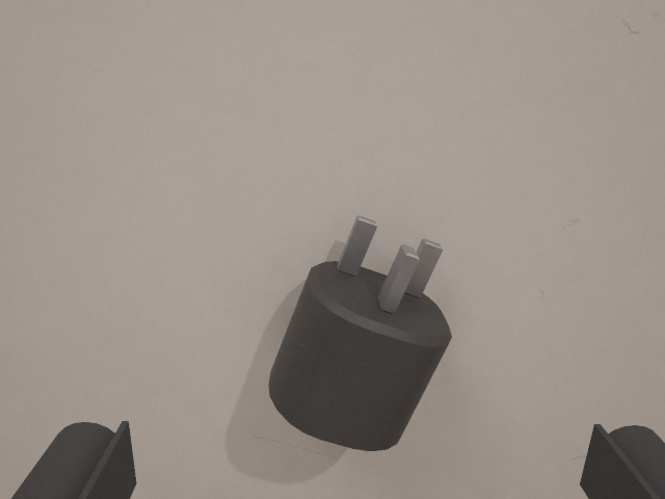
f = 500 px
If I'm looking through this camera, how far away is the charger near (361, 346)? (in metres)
0.132 m

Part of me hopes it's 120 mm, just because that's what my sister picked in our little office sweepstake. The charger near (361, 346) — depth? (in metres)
0.132 m

